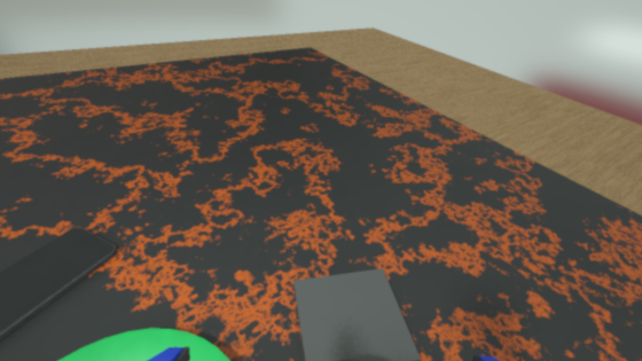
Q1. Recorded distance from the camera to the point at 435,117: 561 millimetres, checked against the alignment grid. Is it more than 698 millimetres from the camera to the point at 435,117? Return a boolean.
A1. False

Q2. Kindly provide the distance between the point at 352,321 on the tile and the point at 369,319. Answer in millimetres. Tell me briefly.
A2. I get 14 millimetres.

